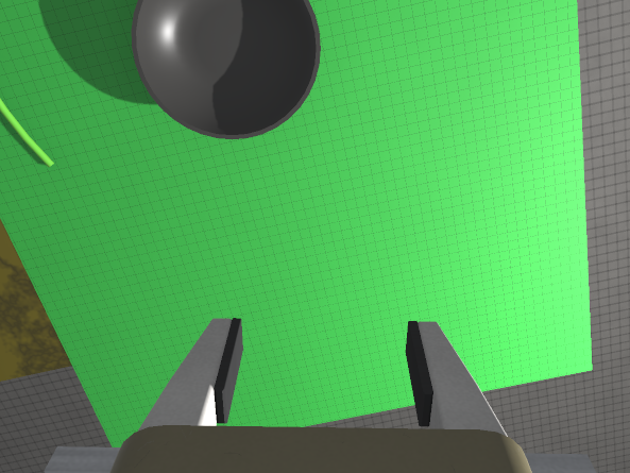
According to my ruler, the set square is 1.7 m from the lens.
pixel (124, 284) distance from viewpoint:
0.49 m
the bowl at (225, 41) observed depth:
0.41 m
